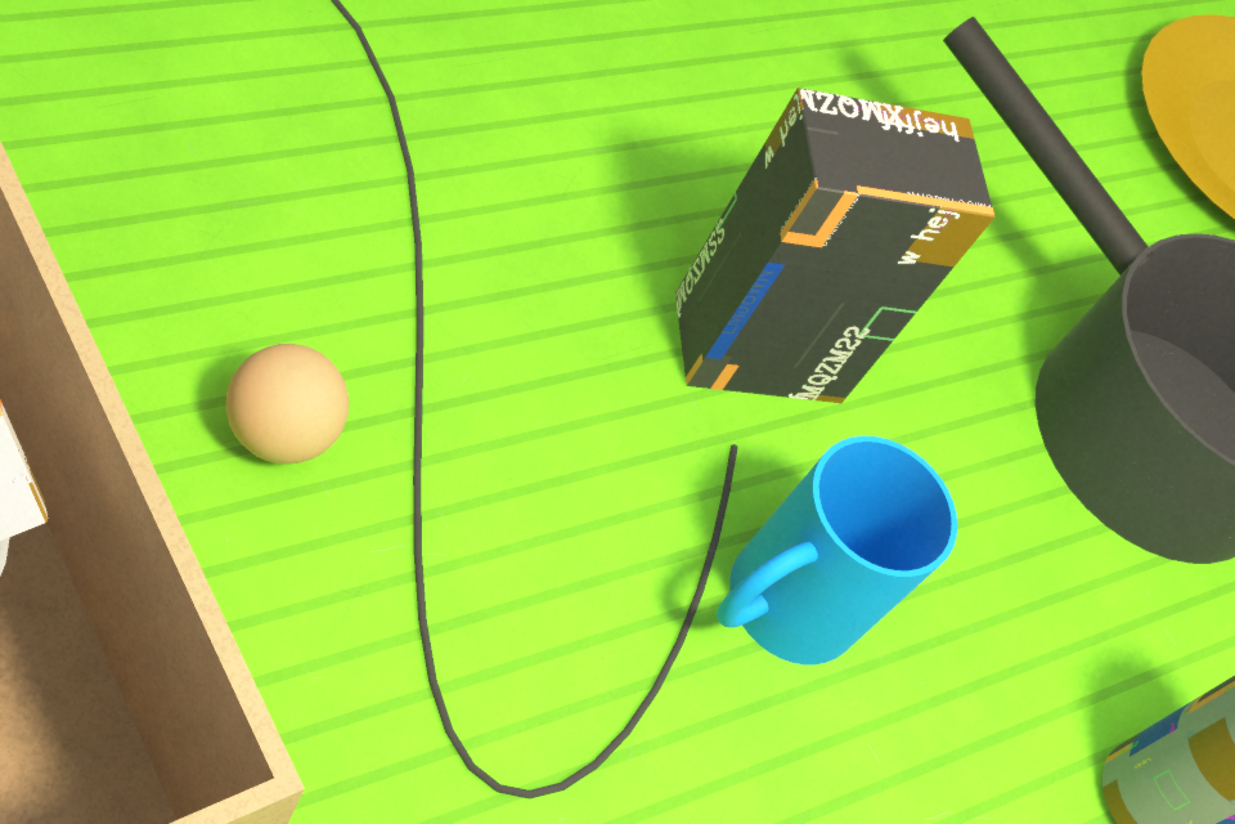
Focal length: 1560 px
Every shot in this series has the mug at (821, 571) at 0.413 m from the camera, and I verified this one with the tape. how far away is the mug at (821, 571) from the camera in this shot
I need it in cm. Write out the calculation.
Distance from the camera ≈ 41.3 cm (from the question)
There's nothing to calculate: the depth is 41.3 cm.
